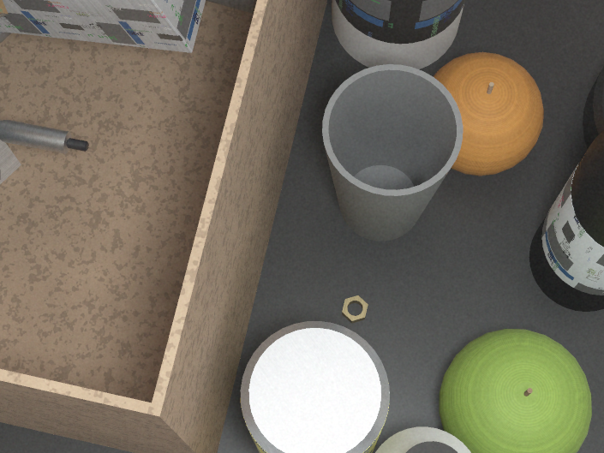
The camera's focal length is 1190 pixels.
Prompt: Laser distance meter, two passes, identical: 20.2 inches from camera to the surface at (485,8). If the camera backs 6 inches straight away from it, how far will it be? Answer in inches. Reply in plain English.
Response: Going by the figure you gave, it's 26.2 inches.

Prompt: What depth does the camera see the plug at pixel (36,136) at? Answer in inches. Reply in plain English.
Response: Seen from the camera, the plug at pixel (36,136) lies at a depth of 17.8 inches.

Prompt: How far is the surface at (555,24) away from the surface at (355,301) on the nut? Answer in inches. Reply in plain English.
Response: The 3D distance between the surface at (355,301) on the nut and the surface at (555,24) comes to 5.9 inches.

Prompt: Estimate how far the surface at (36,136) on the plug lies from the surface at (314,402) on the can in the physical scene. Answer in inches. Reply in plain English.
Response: A string stretched from the surface at (314,402) on the can to the surface at (36,136) on the plug would measure 6.2 inches.

